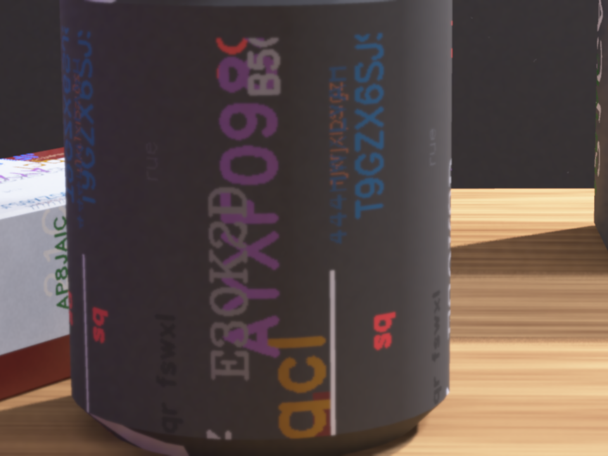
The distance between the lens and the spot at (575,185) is 93.4 cm.
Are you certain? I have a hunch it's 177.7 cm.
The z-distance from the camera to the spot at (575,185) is 93.4 cm.
